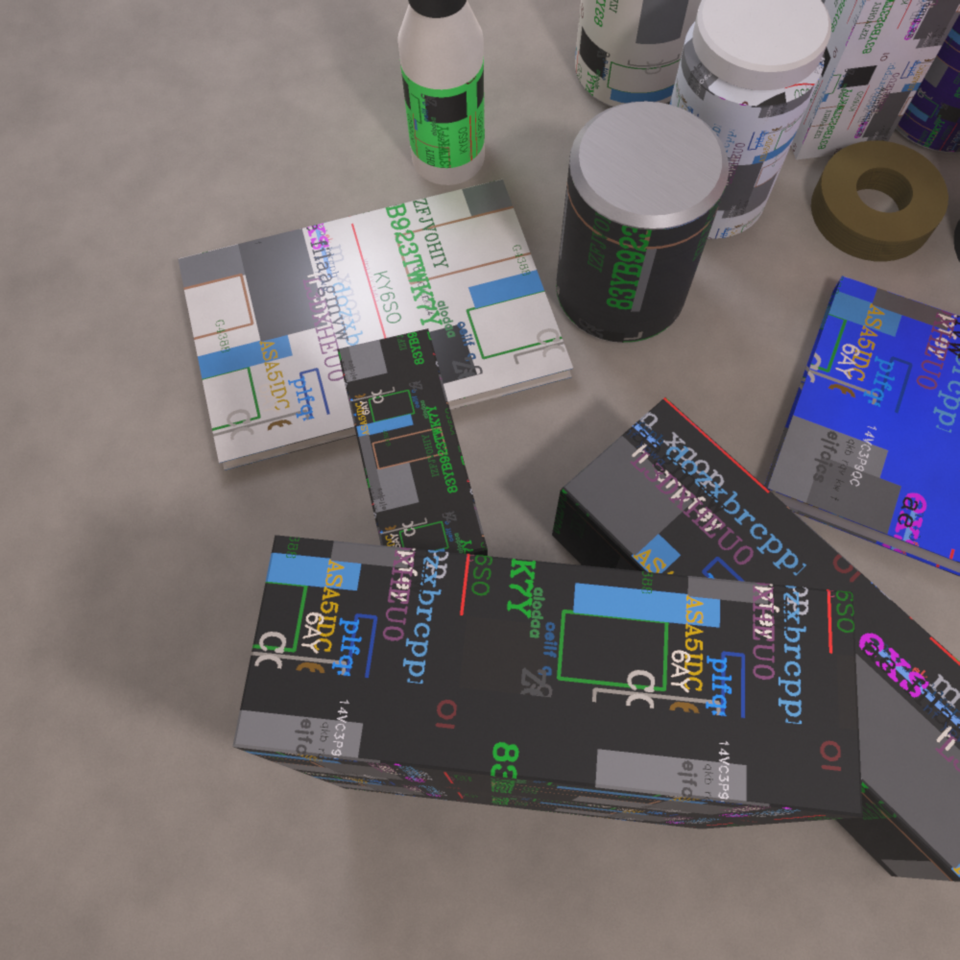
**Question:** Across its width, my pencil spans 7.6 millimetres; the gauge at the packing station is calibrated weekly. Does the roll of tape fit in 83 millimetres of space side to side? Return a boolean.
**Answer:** true

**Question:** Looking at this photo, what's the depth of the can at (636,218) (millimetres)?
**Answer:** 413

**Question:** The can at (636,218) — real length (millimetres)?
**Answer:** 124

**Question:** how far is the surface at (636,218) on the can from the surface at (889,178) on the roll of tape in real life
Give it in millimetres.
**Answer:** 219

